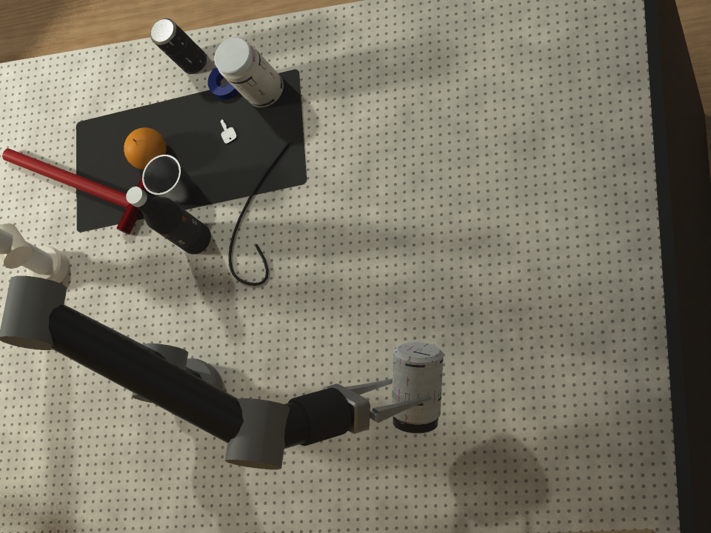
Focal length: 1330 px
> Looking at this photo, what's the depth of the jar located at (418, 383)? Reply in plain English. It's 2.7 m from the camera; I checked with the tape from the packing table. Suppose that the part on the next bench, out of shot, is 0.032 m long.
That's 2.7 m.
